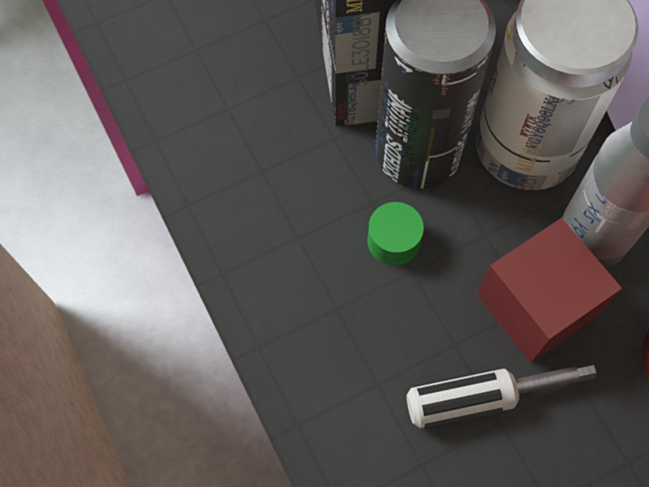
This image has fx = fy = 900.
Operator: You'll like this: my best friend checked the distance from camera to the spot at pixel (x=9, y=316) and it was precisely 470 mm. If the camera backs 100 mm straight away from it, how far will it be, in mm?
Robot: 570 mm
